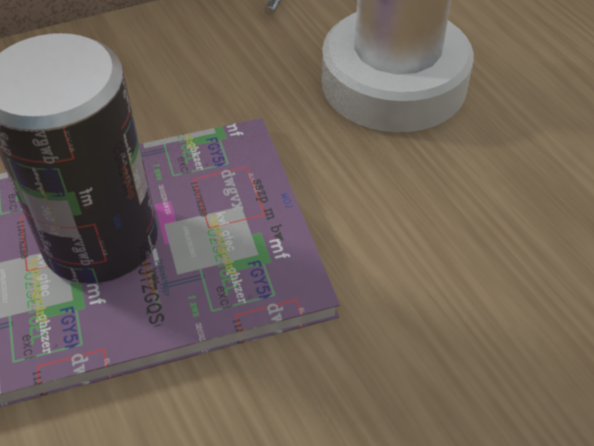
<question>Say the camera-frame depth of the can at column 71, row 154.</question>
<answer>34.7 cm</answer>
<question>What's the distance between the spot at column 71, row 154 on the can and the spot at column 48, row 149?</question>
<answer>1 cm</answer>
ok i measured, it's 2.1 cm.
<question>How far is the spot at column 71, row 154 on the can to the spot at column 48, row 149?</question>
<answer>2.1 cm</answer>
